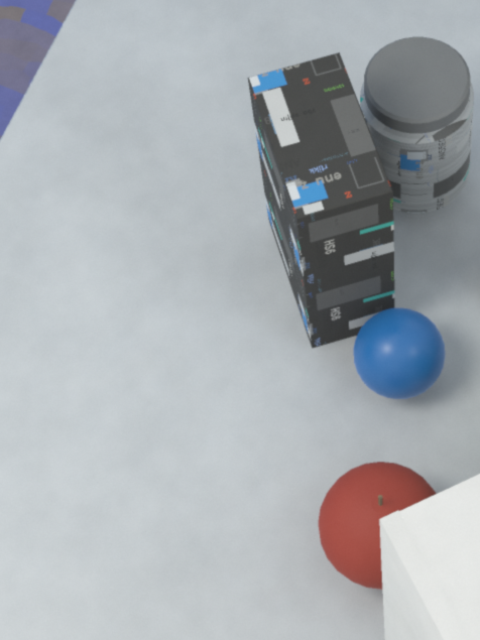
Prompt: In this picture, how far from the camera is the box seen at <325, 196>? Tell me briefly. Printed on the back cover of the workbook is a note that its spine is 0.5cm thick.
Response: I'd say 90cm.

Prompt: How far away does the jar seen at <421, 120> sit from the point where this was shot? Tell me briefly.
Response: Roughly 98.3cm.

